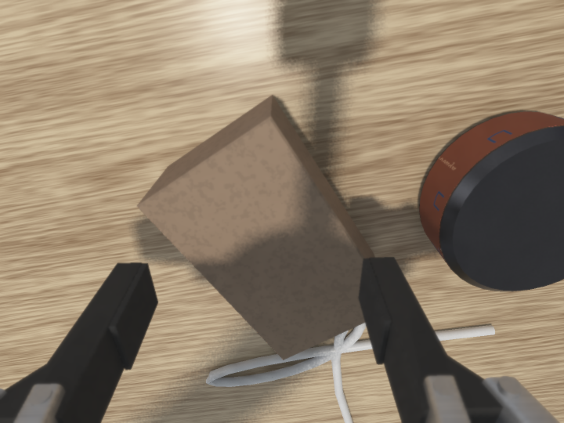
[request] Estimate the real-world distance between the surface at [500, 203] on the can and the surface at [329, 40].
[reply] 0.102m.
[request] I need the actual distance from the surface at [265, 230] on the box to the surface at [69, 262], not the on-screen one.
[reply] 0.134m.
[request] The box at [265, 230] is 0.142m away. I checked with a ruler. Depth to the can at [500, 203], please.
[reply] 0.15m.
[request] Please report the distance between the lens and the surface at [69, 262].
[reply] 0.204m.
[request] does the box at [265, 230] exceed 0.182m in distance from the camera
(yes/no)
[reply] No.
